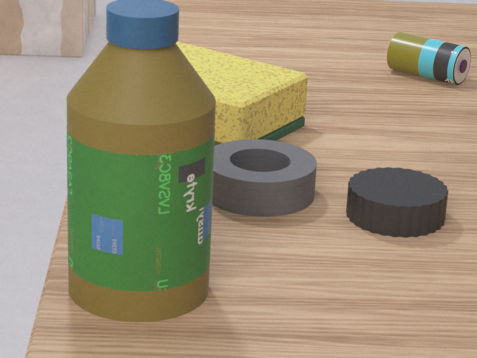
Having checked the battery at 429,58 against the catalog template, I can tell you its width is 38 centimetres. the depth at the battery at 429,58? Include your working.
38 centimetres can't be right, so I'll go by the picture.
True size: about 2.5 cm
Edge pixels: (424, 76), (433, 39)
Size in the image = sqrt((433 - 424)^2 + (76 - 39)^2) = 38 px
Focal length: about 1320 px
Depth = focal length * true size / size in the image = 1320 * 2.5 / 38 = 86.8 cm
